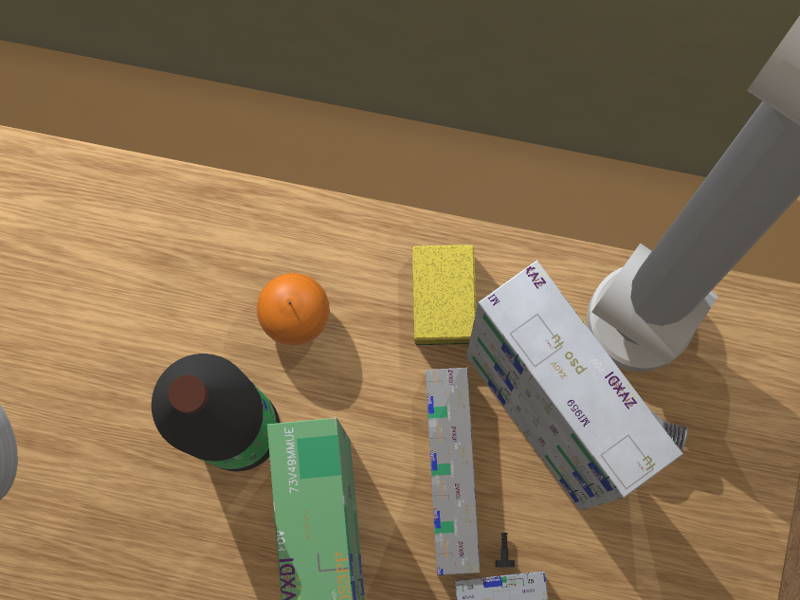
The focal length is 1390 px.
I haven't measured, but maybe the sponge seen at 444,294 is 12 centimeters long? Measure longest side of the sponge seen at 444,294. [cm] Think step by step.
Distance from the camera ~ 139.9 cm
Endpoints: (443, 246), (445, 343)
Size in the image = sqrt((445 - 443)**2 + (343 - 246)**2) = 97 px
True size = distance from the camera * size in the image / focal length = 139.9 * 97 / 1390 = 9.8 cm
